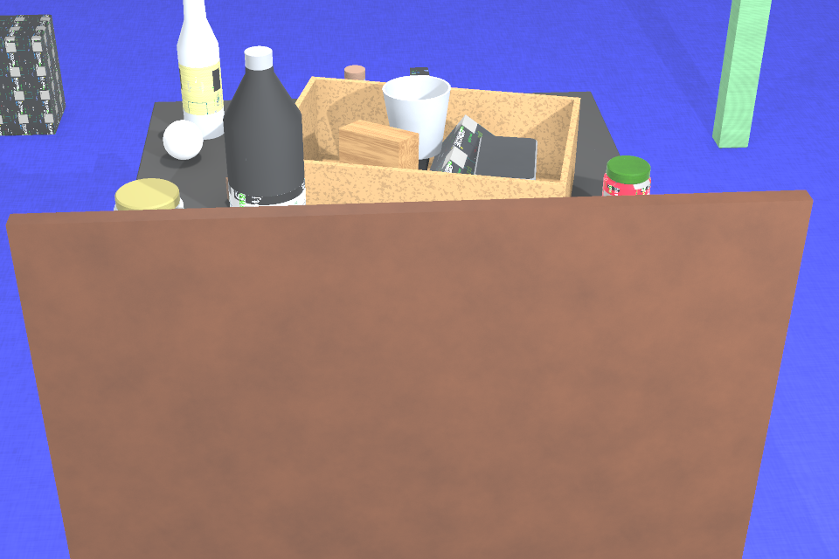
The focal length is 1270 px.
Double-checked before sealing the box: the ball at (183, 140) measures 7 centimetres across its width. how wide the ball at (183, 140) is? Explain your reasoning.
True size ≈ 7.0 cm (as stated)
Answer: 7.0 cm
